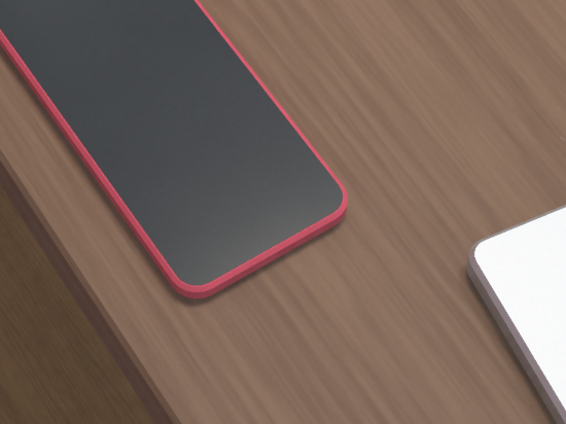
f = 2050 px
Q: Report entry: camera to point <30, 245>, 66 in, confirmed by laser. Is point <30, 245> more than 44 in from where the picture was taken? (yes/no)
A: yes
